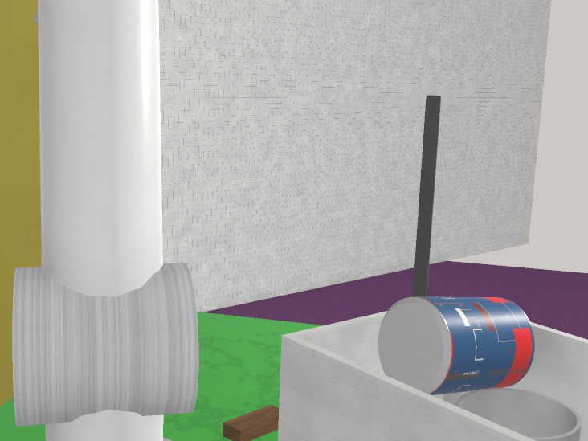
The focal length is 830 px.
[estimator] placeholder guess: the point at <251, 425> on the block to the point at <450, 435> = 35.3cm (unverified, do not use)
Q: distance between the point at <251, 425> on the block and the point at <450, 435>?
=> 25.6cm
